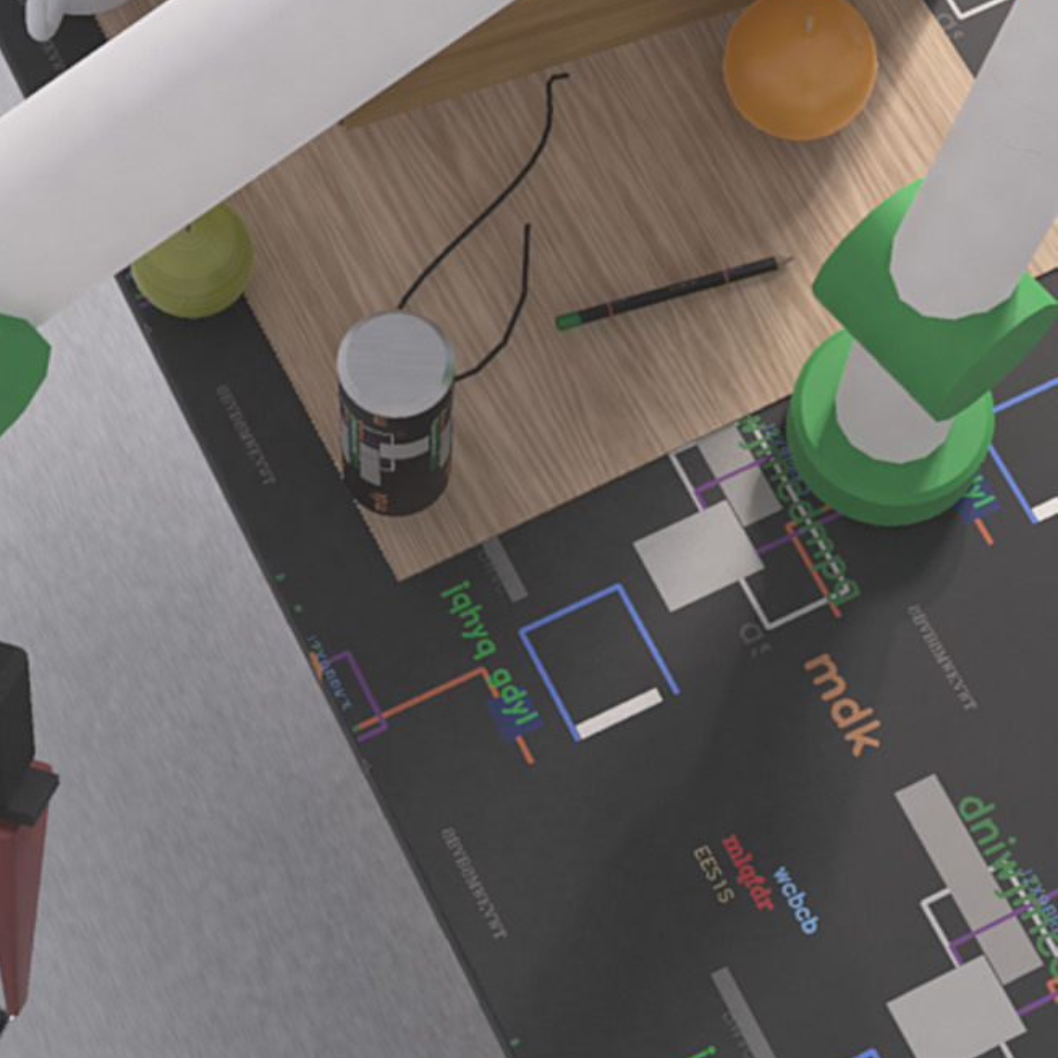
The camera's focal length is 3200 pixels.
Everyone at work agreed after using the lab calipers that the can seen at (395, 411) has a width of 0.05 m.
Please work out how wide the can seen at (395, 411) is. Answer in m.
0.05
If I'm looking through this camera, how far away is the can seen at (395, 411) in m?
1.41
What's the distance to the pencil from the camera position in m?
1.57
